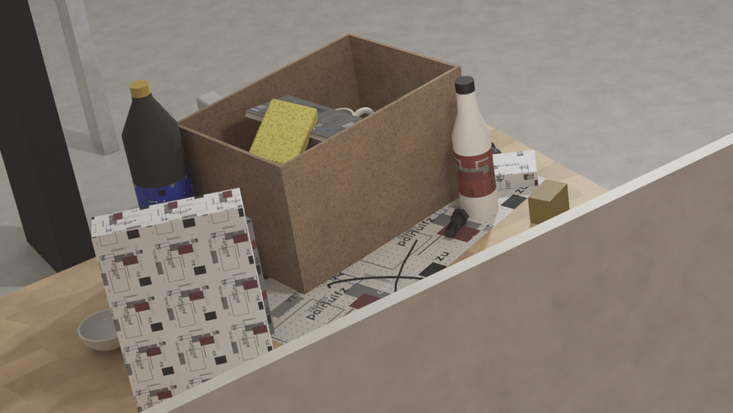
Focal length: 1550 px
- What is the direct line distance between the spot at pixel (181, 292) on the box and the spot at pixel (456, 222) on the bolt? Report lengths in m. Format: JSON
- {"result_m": 0.58}
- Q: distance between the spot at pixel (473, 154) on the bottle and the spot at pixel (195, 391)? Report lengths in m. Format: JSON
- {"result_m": 0.88}
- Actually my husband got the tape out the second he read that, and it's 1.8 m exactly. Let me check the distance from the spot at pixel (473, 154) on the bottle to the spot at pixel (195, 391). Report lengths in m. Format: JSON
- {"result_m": 1.8}
